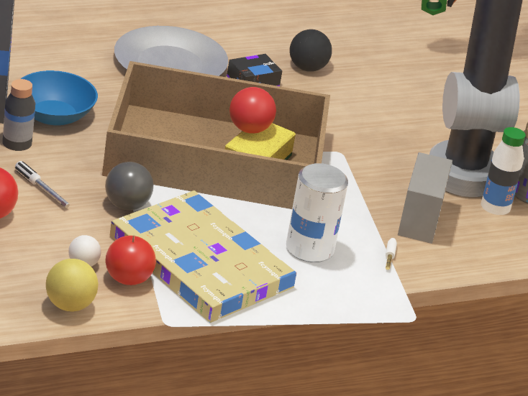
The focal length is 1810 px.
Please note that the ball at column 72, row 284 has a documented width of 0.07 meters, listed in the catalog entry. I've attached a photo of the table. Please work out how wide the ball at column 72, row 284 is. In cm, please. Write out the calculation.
Real size: about 7.0 cm (given)
So the width is 7.0 cm.
